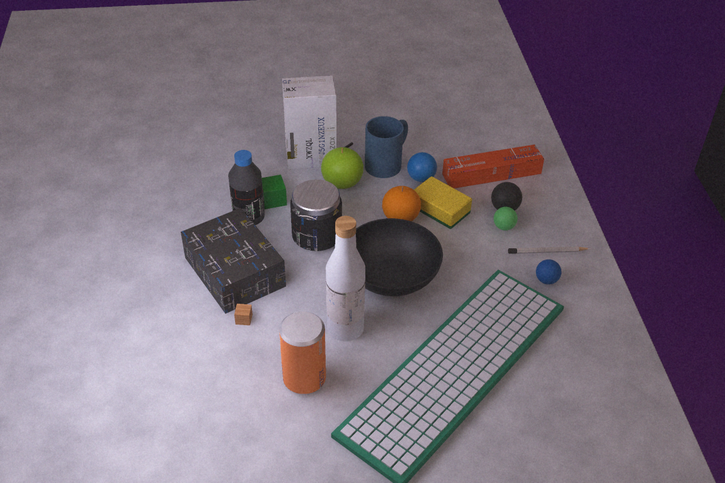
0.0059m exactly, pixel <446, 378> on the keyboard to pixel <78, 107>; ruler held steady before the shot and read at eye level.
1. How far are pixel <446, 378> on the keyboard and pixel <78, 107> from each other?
0.0059m can't be right. It looks like about 1.01m.
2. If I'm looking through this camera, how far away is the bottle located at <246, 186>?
1.55m
